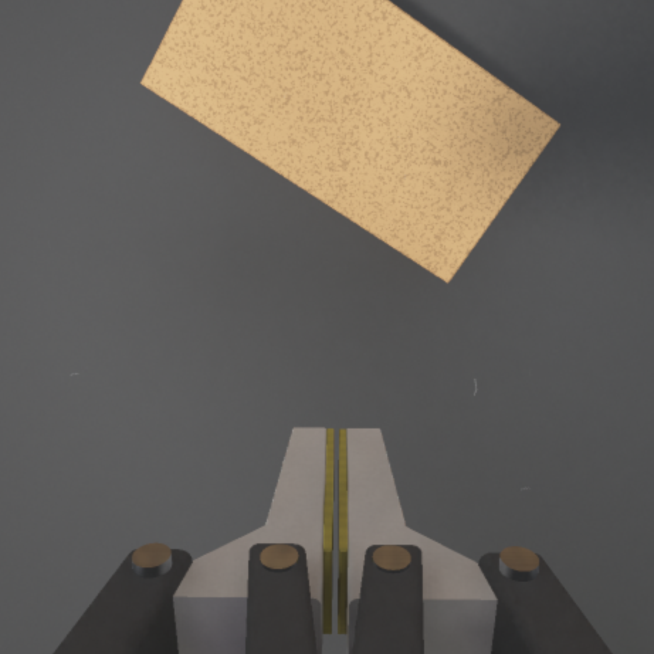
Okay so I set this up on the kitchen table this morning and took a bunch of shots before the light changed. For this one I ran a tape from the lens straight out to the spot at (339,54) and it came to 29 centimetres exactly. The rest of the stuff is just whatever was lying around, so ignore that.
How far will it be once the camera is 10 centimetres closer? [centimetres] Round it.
19 centimetres
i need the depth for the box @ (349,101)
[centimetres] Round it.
30 centimetres
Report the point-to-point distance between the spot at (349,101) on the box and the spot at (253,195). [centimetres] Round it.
7 centimetres
